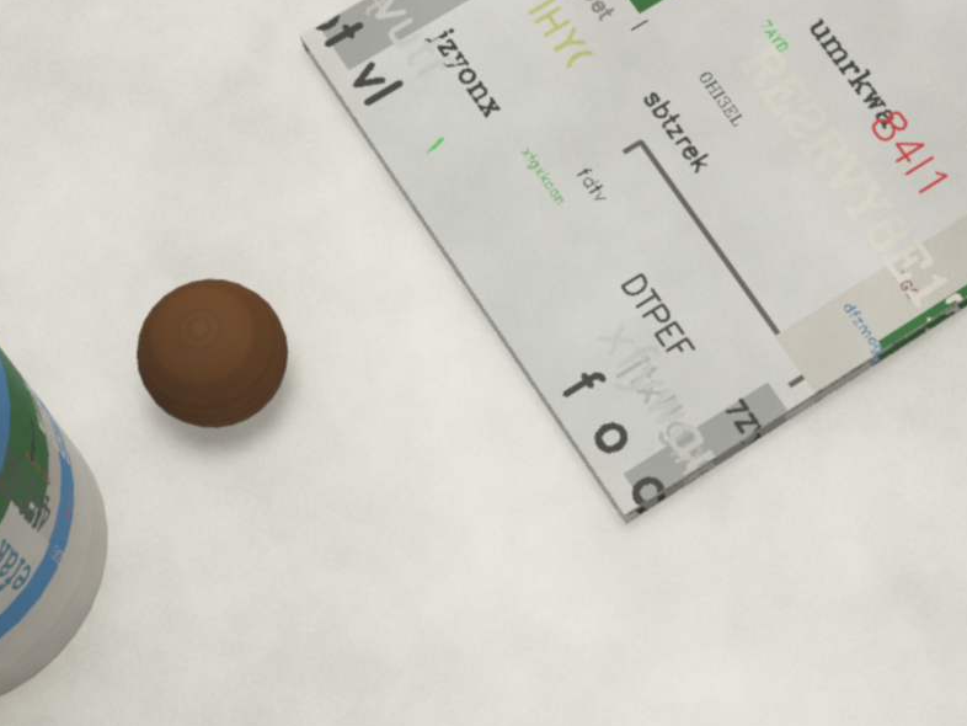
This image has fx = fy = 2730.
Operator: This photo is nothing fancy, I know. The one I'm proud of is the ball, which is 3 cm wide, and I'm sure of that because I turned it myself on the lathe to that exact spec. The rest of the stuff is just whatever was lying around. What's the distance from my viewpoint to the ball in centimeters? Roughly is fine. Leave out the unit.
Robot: 55
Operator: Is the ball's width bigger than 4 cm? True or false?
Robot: False
